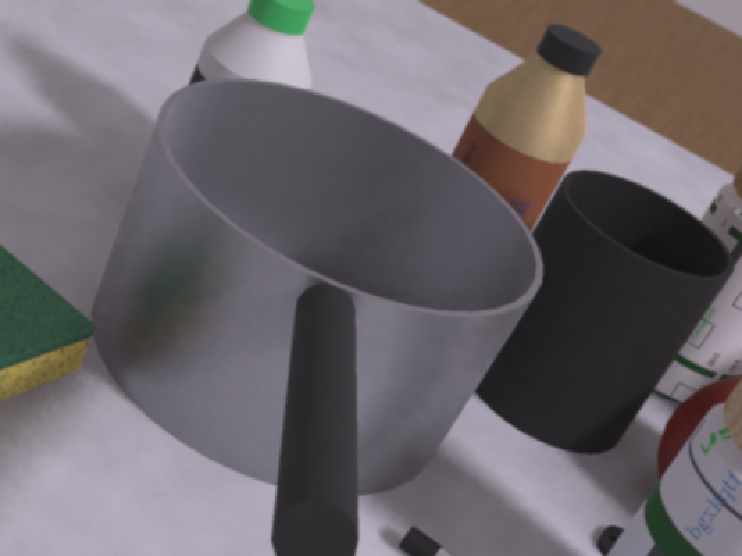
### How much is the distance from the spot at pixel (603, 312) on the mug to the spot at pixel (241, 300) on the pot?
Straight-line distance, the spot at pixel (603, 312) on the mug to the spot at pixel (241, 300) on the pot: 18.9 centimeters.

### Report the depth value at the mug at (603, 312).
The camera sees the mug at (603, 312) at a depth of 61.5 centimeters.

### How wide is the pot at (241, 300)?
The physical width of the pot at (241, 300) comes out to 15.8 centimeters.

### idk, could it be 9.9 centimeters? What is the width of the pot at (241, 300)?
Width-wise, the pot at (241, 300) comes in at 15.8 centimeters.

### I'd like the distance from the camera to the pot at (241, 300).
The z-distance from the camera to the pot at (241, 300) is 51.3 centimeters.

